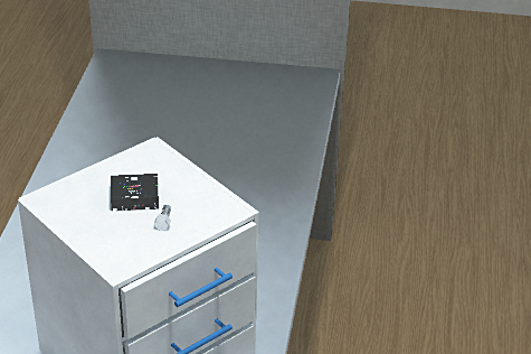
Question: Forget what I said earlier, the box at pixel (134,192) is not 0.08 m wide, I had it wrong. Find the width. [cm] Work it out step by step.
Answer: Depth ≈ 206.9 cm
Edges: (111, 192), (158, 192)
Apparent span = 158 − 111 = 47 px
Focal length ≈ 1150 px
Actual span = depth × apparent span / focal length = 206.9 × 47 / 1150 = 8.5 cm
